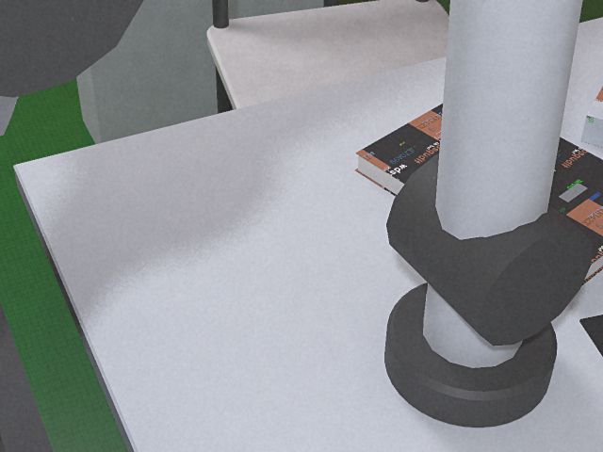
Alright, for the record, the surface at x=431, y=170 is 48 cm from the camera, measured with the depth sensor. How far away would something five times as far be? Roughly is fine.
240 cm
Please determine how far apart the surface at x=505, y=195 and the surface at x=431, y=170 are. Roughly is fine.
5 cm
